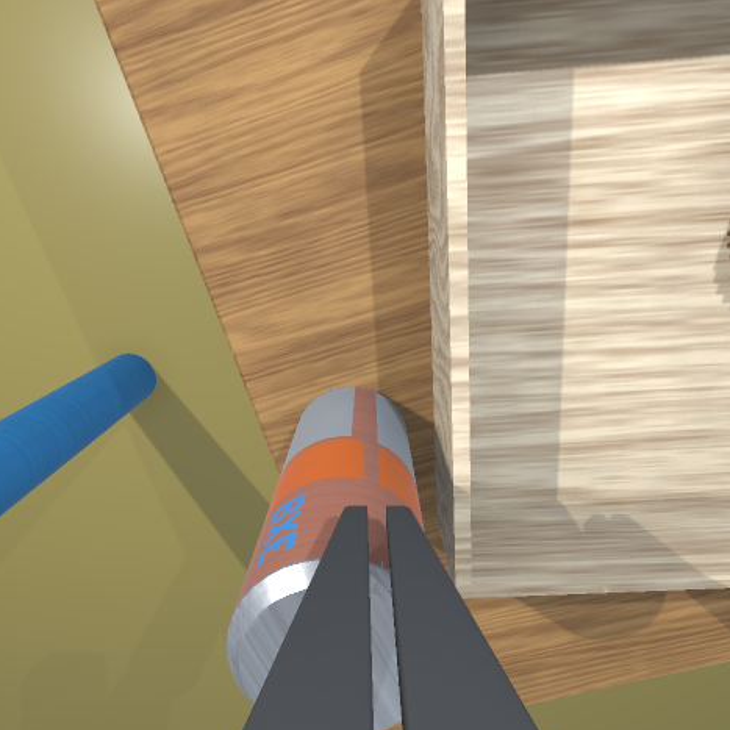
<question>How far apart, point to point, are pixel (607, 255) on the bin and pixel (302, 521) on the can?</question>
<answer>173mm</answer>
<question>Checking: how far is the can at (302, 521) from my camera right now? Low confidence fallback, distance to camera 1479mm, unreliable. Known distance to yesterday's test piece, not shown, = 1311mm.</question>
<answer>135mm</answer>
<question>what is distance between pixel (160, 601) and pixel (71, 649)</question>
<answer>241mm</answer>
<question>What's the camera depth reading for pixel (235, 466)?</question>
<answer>962mm</answer>
